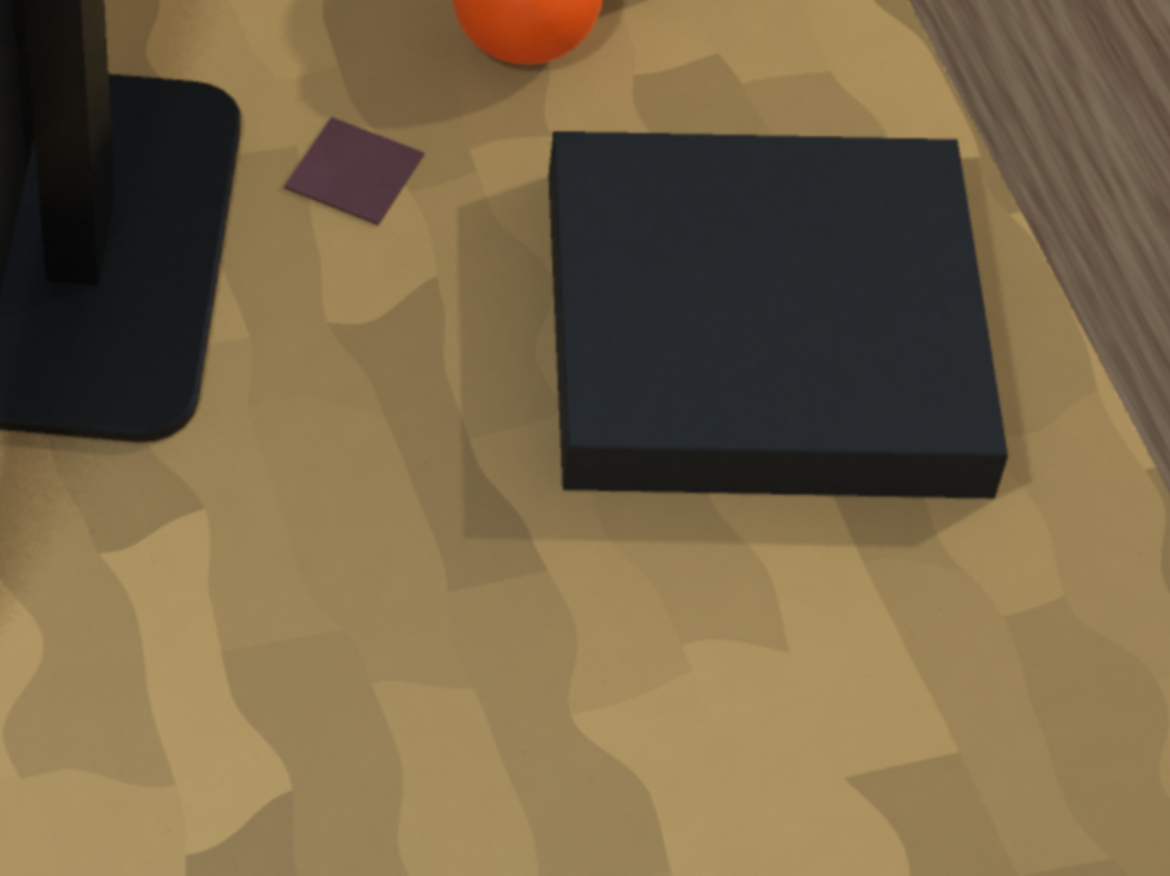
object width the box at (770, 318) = 0.6 ft
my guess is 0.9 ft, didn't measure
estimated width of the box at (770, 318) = 0.6 ft
